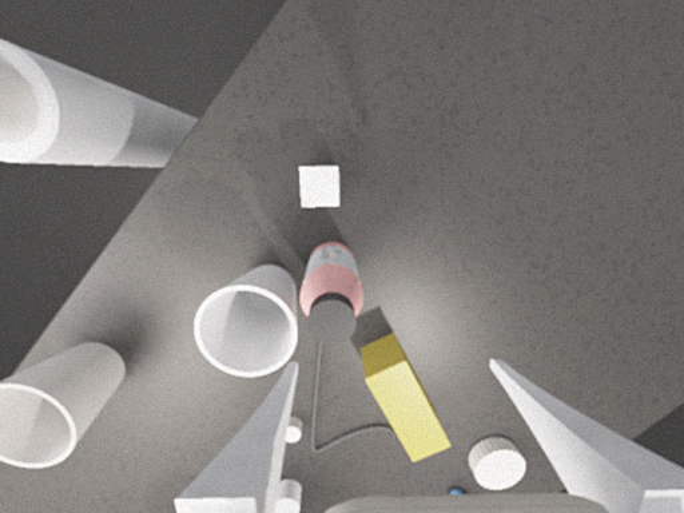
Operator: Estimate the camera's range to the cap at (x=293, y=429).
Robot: ~33.1 cm.
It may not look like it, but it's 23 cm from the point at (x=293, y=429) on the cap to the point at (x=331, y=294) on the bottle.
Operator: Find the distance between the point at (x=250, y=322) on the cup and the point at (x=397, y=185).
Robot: ~19 cm.
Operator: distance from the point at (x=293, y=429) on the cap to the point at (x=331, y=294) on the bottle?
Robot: 23 cm.
